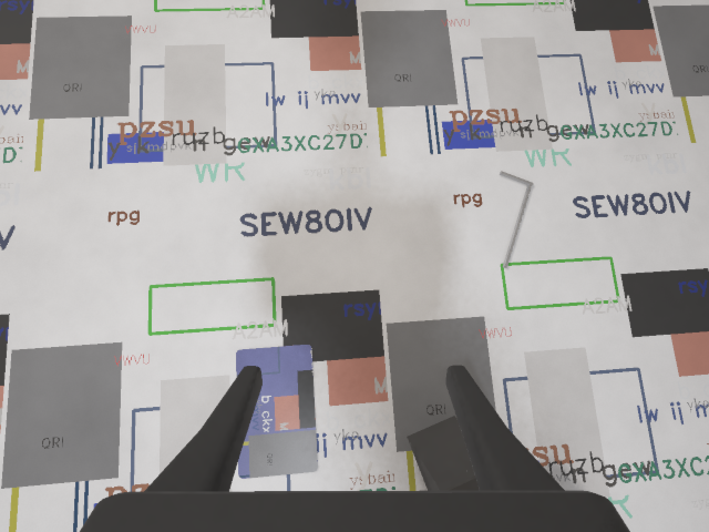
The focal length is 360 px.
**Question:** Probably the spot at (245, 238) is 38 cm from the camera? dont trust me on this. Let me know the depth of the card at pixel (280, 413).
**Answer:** 25.4 cm

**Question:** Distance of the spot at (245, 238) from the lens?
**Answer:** 27.3 cm

